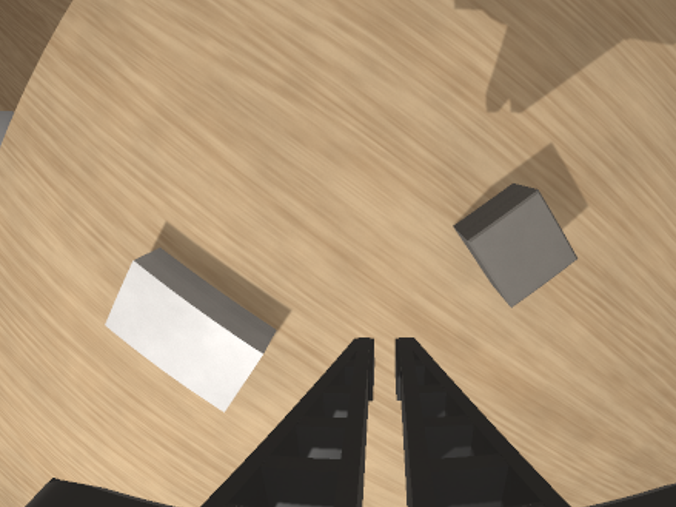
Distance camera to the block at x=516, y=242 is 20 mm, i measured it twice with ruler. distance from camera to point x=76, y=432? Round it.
Around 31 centimeters
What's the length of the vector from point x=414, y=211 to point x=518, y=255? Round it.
Around 7 centimeters
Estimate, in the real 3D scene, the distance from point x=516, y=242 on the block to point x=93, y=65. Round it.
Around 28 centimeters
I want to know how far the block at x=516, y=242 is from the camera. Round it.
About 20 centimeters, going by the photo. Is 20 mm a typo?
